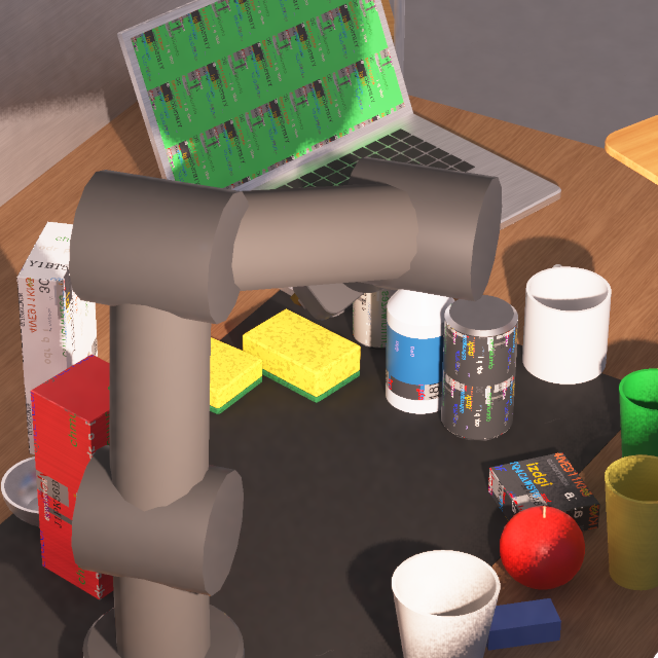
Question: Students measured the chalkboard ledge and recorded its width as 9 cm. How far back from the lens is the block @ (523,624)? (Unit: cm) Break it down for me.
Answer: True size ≈ 5.8 cm
Opposite edges: (491, 628), (559, 618)
Apparent size = sqrt((559 - 491)^2 + (628 - 618)^2) = 69 px
Focal length ≈ 2720 px
Depth = focal length * true size / apparent size = 2720 * 5.8 / 69 = 228.6 cm
